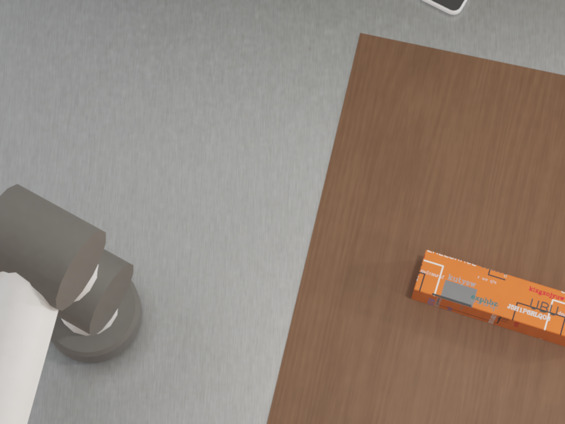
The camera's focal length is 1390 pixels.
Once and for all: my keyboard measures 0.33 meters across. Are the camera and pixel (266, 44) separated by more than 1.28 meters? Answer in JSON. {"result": true}
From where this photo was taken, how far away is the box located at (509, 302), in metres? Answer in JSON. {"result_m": 1.46}
